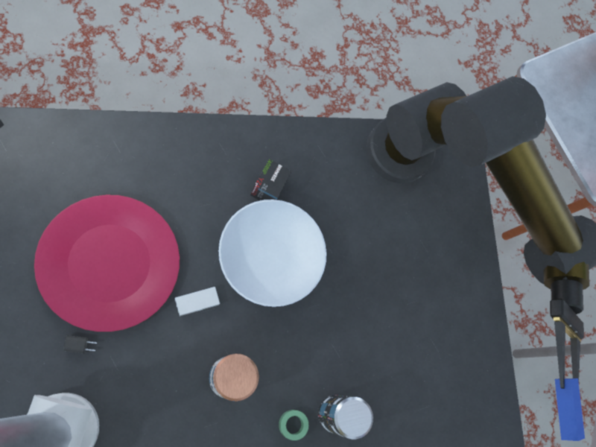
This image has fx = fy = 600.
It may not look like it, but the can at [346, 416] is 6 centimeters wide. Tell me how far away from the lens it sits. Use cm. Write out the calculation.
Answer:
True size ≈ 6.0 cm, as given
Edges: (339, 434), (351, 396)
Apparent size = √((351 − 339)² + (434 − 396)²) = 40 px
Distance = focal length × true size ÷ apparent size = 600 × 6.0 ÷ 40 = 90.0 cm
